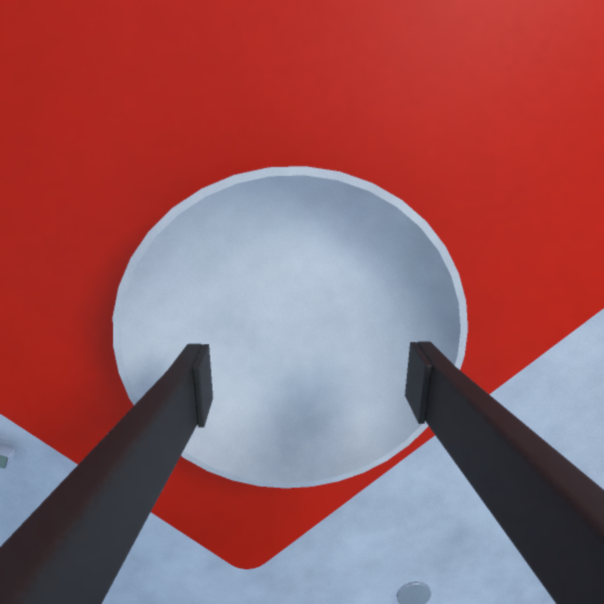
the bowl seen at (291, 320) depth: 19.7 cm.
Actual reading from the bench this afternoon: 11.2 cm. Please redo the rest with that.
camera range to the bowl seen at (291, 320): 11.2 cm.
